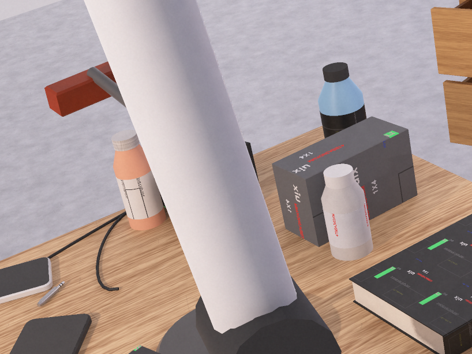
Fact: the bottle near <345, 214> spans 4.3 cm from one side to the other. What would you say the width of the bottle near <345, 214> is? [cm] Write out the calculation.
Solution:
True span ≈ 4.3 cm (as stated)
Answer: 4.3 cm
